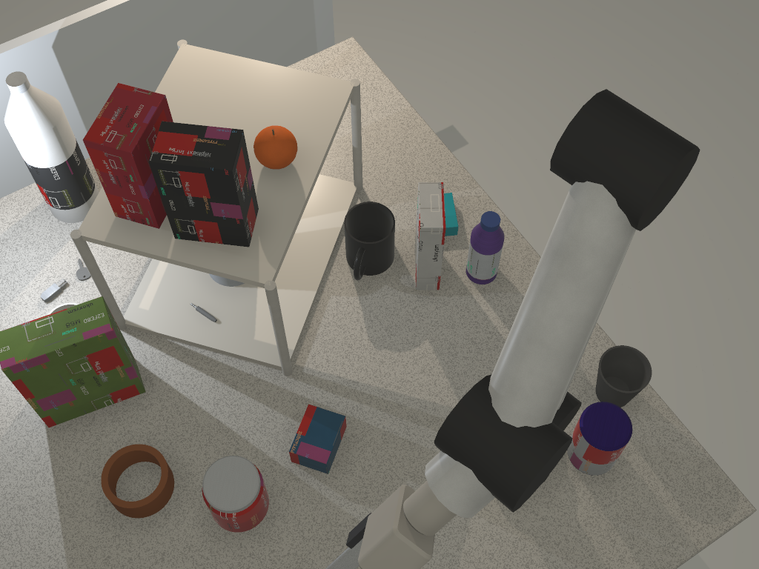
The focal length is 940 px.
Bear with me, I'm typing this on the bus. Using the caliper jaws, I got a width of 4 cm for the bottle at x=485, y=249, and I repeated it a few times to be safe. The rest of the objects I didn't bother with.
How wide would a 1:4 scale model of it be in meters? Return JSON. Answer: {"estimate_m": 0.01}
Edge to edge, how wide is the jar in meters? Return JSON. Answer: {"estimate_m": 0.07}
